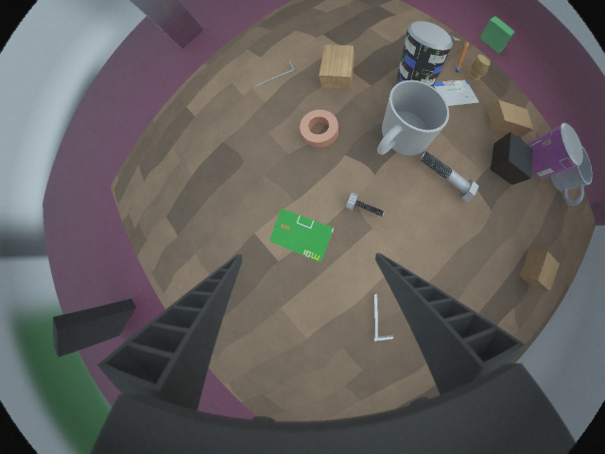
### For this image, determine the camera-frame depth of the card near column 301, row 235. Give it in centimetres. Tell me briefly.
Maybe 32.2cm.

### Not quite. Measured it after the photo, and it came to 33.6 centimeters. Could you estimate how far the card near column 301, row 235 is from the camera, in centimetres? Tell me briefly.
That's 33.6cm.

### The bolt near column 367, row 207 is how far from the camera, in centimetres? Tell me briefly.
That's 30.2cm.

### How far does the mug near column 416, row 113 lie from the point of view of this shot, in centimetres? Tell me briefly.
It's 29.1cm away.

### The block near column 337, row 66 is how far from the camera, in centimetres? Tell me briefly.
Depth: 29.7cm.

